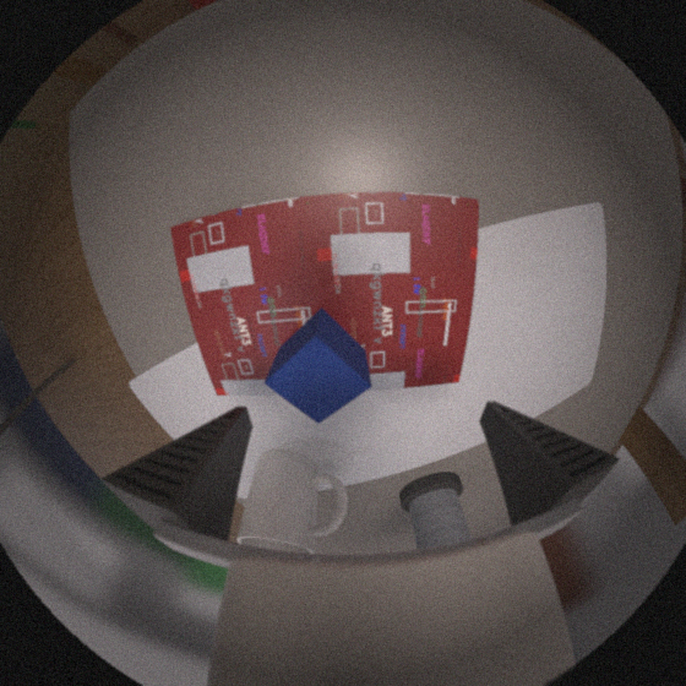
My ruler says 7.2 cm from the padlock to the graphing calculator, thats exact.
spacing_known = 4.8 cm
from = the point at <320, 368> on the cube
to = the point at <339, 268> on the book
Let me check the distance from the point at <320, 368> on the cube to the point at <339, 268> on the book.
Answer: 4.8 cm
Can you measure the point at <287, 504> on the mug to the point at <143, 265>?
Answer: ~18.3 cm
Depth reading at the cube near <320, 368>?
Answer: ~9.9 cm
